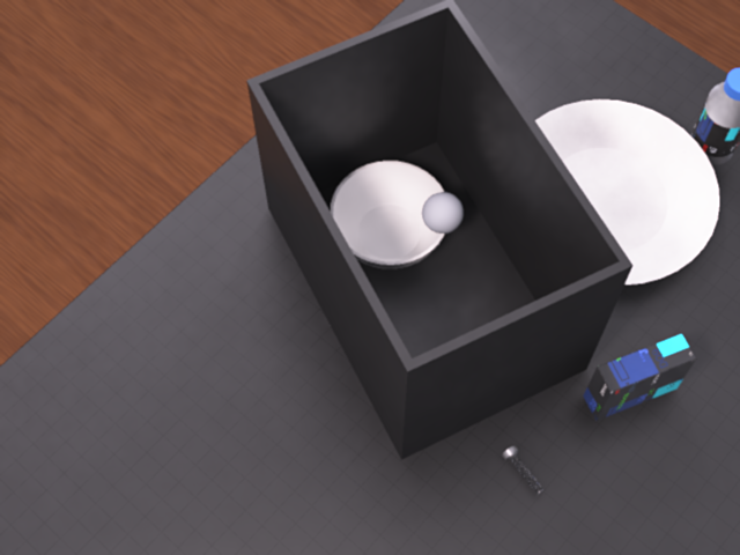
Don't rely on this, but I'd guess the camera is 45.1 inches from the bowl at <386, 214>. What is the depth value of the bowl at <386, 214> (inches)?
45.5
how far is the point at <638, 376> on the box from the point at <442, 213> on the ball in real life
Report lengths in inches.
9.2
